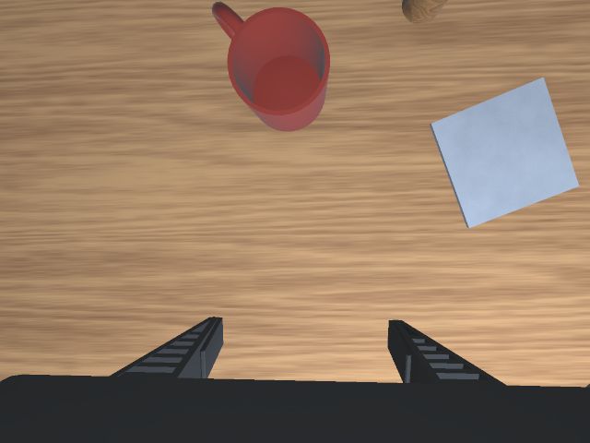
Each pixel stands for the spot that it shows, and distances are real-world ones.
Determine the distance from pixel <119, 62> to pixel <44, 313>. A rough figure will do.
~0.25 metres

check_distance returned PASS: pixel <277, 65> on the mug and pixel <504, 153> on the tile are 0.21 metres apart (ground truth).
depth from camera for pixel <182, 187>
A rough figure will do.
~0.33 metres

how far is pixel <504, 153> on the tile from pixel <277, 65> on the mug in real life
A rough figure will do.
0.21 metres

